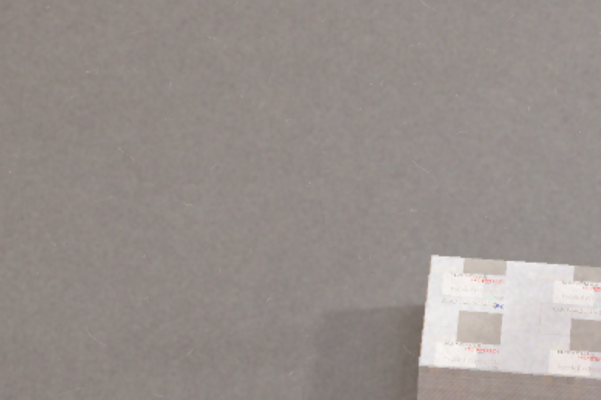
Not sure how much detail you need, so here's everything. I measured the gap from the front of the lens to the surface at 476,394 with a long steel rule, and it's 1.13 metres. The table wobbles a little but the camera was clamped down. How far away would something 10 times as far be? 11.3 metres.
